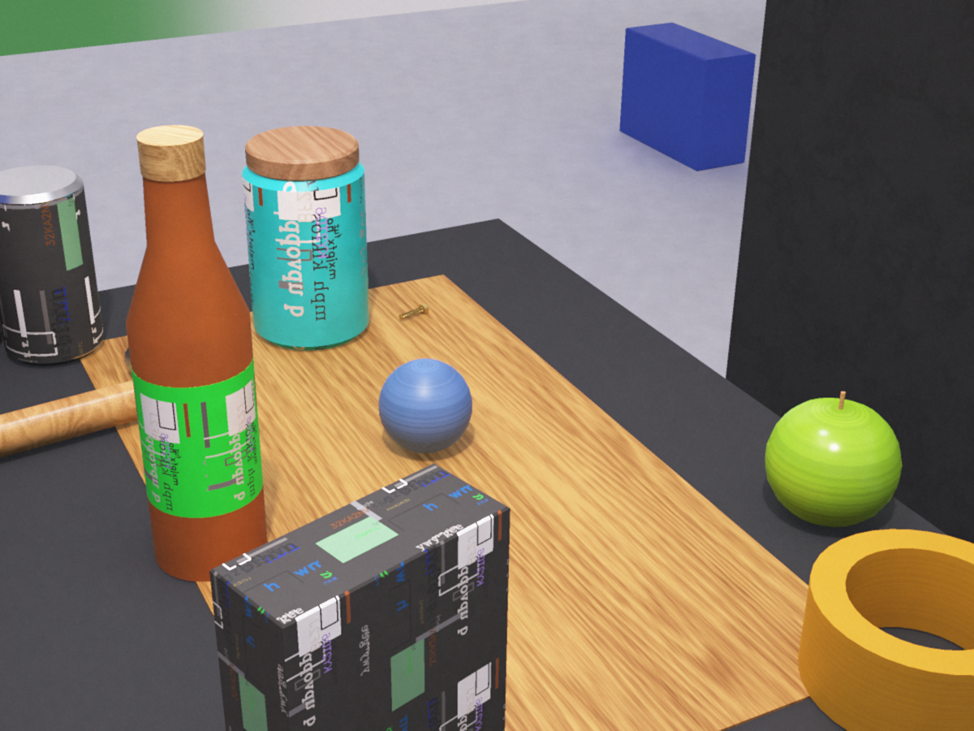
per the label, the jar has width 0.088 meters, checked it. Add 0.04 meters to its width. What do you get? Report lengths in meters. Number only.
0.128

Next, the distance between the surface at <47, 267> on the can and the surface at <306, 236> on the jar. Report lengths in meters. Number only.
0.183

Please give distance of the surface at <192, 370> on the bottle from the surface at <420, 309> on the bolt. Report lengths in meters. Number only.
0.387

